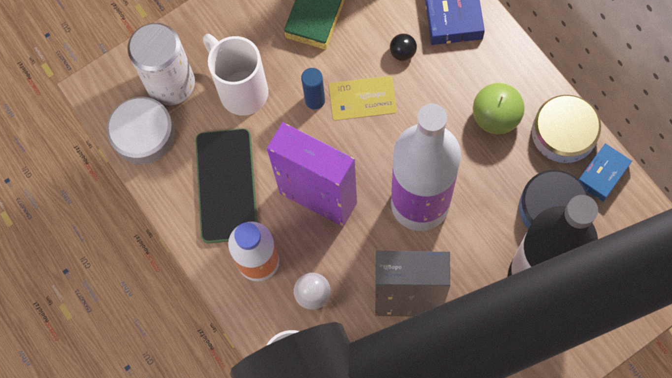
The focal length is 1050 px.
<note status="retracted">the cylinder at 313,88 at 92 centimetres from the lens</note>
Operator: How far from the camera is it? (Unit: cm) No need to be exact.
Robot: ~134 centimetres
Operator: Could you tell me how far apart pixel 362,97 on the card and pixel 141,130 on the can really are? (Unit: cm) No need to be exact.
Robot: ~30 centimetres
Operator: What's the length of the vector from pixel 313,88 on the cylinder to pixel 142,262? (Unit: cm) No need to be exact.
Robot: ~87 centimetres
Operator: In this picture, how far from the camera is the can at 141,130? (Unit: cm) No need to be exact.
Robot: ~137 centimetres
